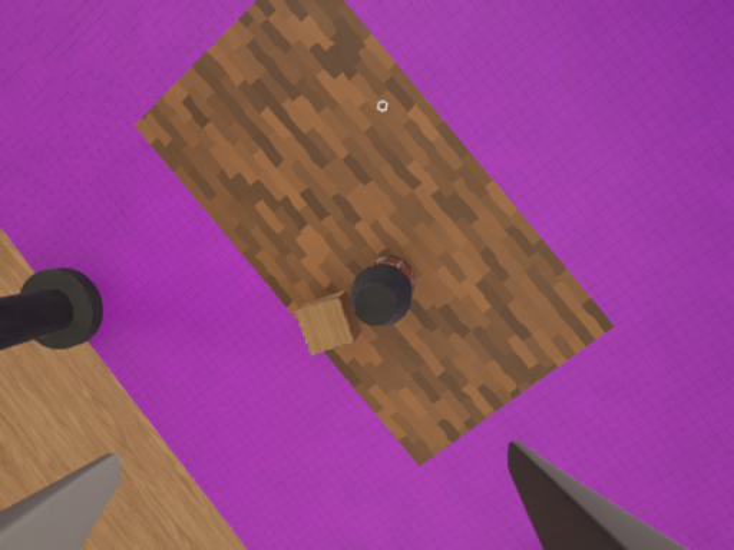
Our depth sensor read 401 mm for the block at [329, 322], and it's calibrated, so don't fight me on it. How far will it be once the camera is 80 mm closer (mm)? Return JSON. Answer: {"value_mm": 321}
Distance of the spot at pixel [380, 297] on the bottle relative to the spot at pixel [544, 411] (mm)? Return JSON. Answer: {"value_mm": 226}
